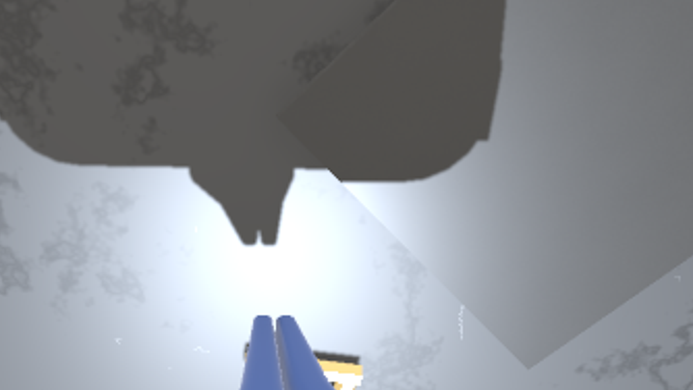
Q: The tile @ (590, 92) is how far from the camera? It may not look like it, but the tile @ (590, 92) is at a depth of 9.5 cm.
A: The distance from the camera to the tile @ (590, 92) is 9.5 cm.
